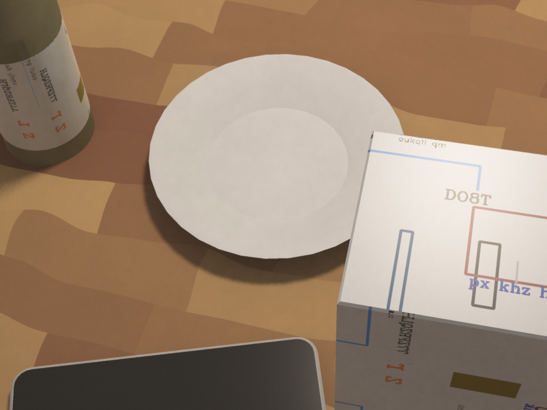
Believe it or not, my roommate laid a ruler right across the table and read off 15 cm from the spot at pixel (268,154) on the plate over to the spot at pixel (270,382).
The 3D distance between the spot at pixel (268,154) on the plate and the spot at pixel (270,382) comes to 15 cm.
